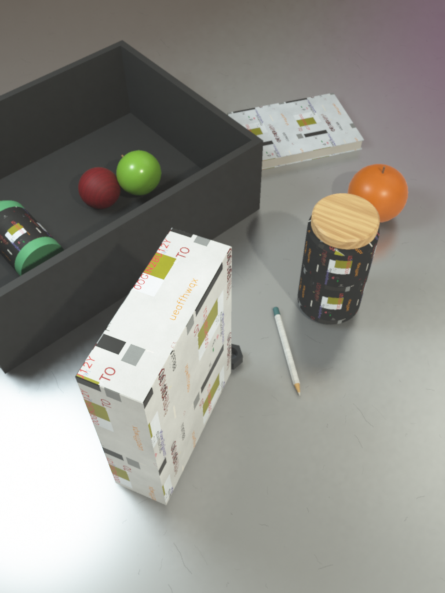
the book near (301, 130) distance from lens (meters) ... 0.97
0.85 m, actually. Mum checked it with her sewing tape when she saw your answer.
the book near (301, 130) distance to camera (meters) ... 0.85
